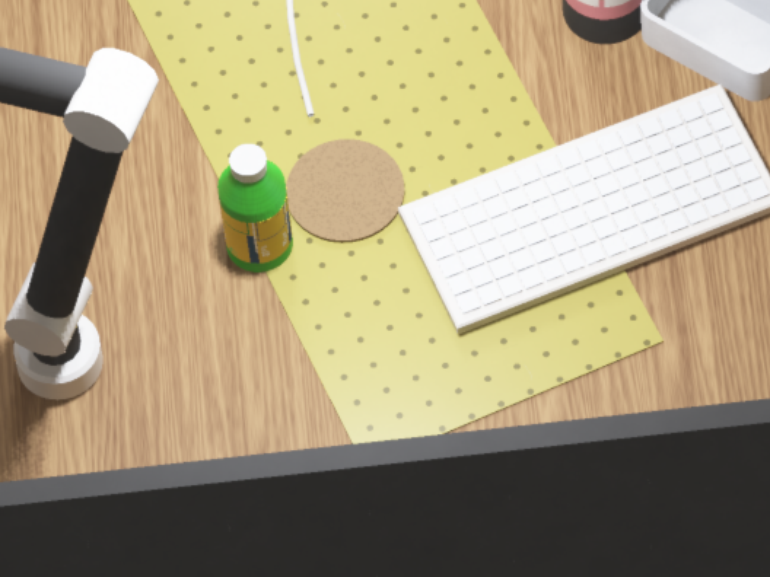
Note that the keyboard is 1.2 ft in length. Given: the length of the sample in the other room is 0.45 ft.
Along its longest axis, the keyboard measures 1.2 ft.
